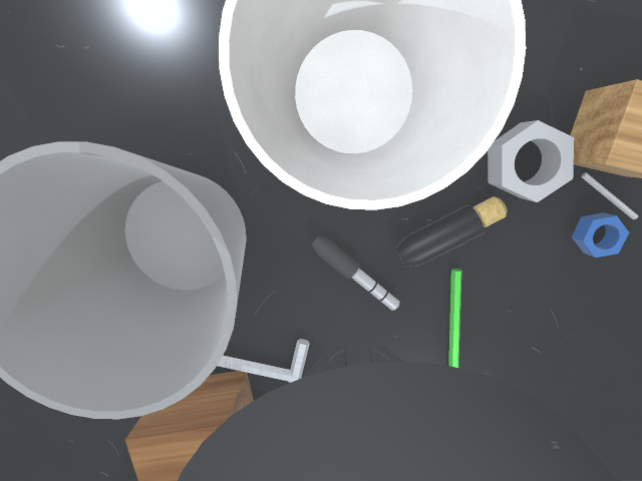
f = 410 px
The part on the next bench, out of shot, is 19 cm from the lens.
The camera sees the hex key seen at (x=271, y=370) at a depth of 22.3 cm.
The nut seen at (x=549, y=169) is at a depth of 19.4 cm.
